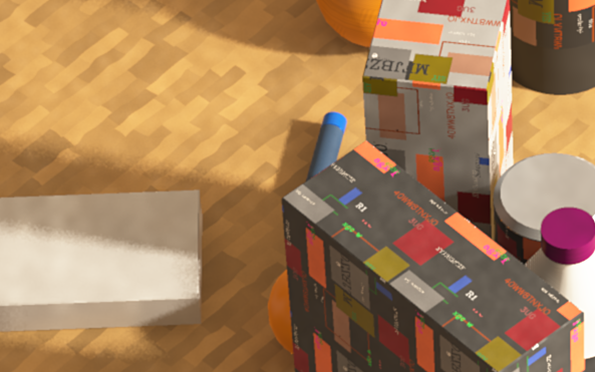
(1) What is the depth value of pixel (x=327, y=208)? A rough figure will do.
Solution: 8ft
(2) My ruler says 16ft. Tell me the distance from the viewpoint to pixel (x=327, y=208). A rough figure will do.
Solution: 16ft
